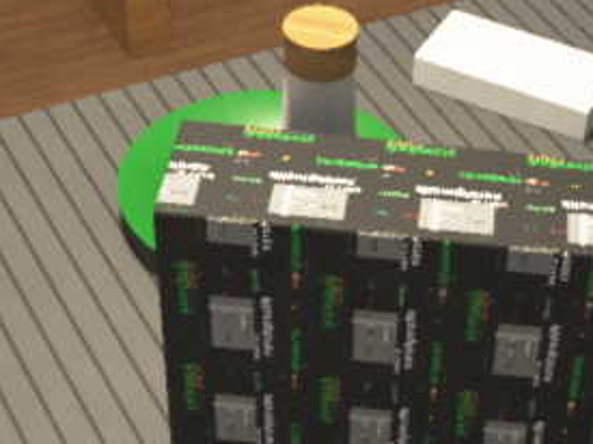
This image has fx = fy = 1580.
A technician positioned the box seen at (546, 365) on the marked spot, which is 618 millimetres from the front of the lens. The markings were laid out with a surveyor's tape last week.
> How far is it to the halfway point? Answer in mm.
309 millimetres
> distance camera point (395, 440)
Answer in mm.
659 millimetres
